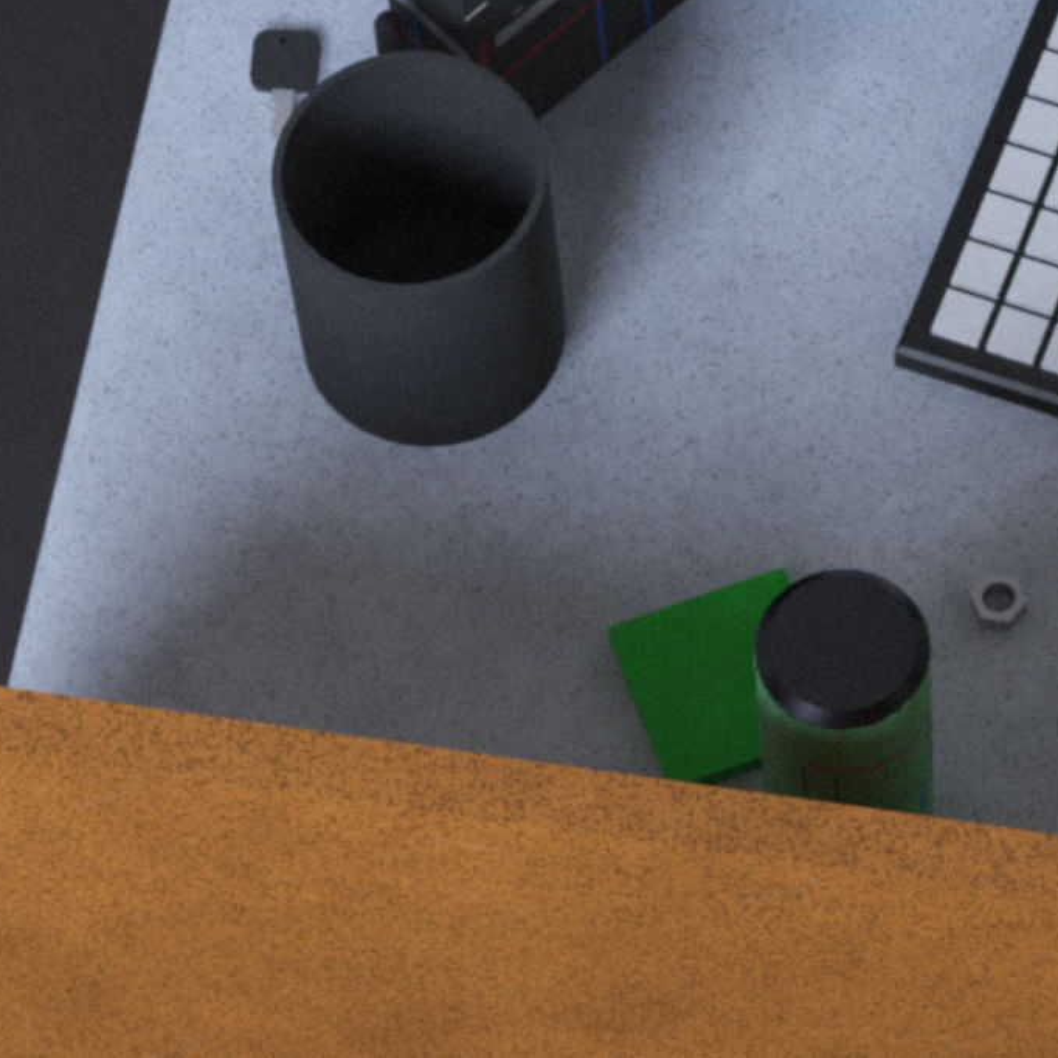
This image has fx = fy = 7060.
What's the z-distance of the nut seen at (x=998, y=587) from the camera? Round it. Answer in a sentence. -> The z-distance from the camera to the nut seen at (x=998, y=587) is 227 centimetres.
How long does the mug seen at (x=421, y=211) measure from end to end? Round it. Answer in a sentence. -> Along its longest axis, the mug seen at (x=421, y=211) measures 14 centimetres.
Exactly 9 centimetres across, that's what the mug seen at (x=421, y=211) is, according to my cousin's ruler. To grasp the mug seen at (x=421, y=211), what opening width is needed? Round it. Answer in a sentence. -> Edge to edge, the mug seen at (x=421, y=211) spans 9 centimetres.
